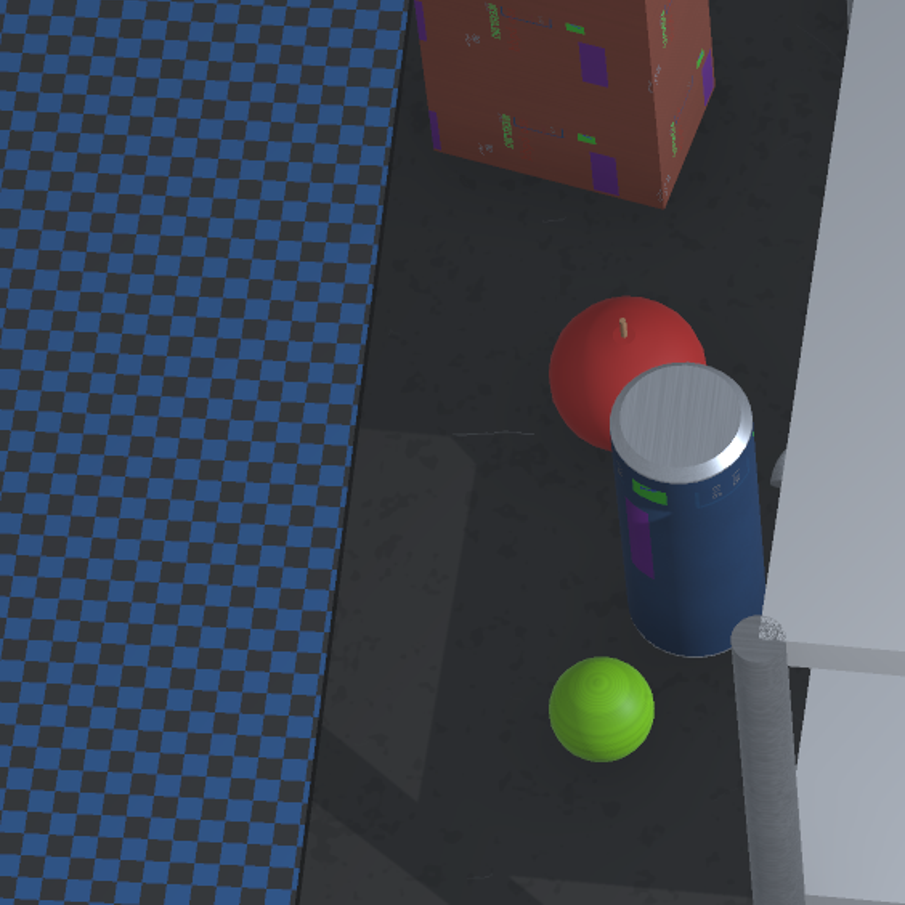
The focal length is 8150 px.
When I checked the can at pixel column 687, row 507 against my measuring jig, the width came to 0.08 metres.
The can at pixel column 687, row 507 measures 0.08 metres across.
